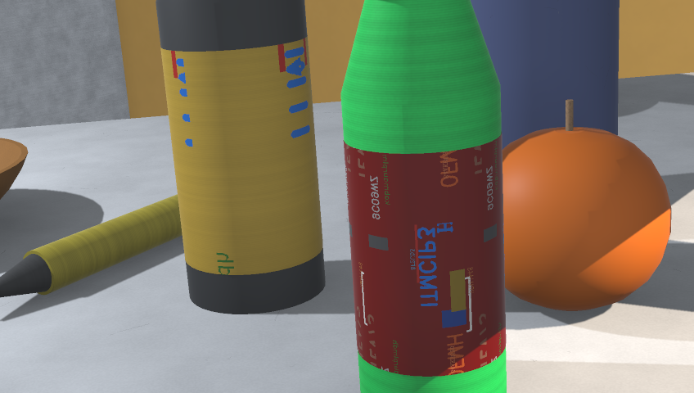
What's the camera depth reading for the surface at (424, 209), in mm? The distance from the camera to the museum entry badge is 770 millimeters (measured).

250 millimeters.

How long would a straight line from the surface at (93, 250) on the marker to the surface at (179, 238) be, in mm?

55 millimeters.

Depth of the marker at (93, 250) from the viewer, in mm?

392 millimeters.

